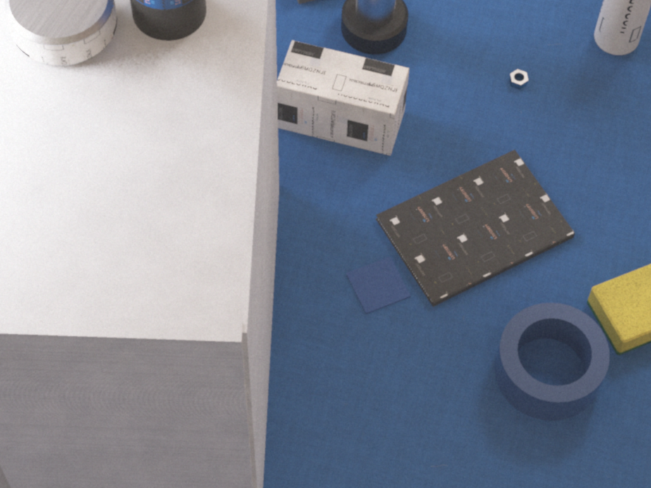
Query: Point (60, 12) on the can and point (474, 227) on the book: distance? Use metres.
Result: 0.619 m
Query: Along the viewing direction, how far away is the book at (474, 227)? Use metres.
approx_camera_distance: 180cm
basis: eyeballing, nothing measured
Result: 1.645 m
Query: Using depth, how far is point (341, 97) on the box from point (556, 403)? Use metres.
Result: 0.406 m
